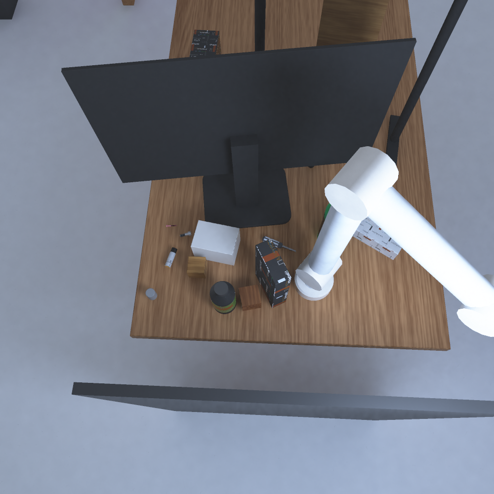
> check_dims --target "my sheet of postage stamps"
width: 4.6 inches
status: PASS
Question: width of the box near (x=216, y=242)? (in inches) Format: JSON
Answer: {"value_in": 4.2}

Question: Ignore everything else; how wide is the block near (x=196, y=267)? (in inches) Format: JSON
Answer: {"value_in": 1.7}

